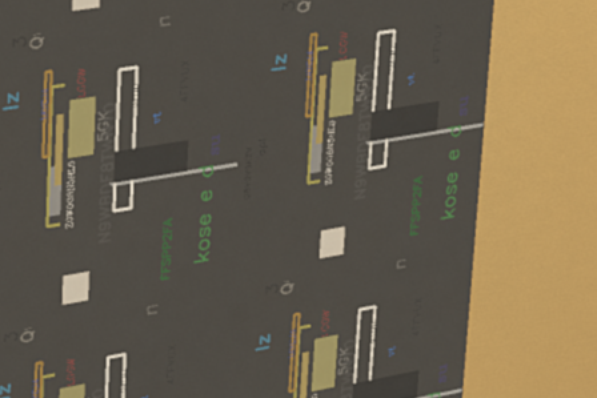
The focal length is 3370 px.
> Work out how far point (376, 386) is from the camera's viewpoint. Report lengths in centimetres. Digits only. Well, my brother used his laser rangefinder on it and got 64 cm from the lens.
64
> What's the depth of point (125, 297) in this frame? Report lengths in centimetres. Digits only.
60.1
